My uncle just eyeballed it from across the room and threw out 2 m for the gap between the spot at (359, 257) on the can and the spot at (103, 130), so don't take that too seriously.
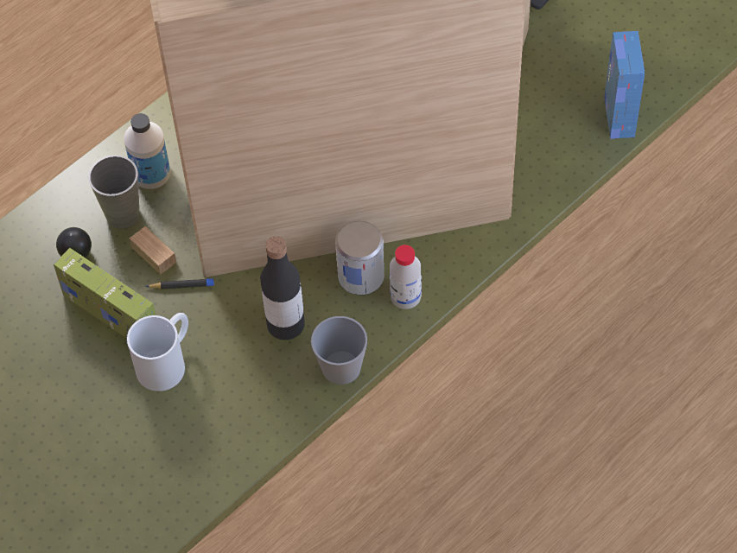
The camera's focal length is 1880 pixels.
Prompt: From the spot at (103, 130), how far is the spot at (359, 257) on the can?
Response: They're about 1.5 m apart.

